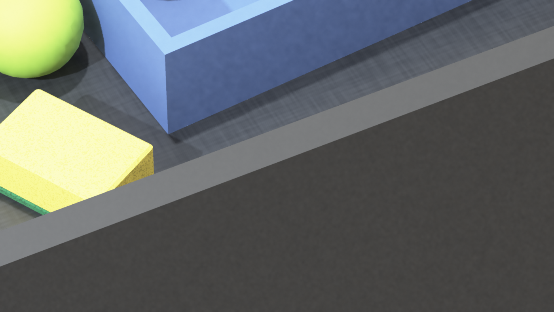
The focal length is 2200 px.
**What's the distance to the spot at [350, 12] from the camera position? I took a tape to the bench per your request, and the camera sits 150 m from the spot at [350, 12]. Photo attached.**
It looks closer to 150.1 centimetres, so I'd double-check that 150 m.

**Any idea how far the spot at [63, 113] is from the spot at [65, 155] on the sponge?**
~3.7 centimetres

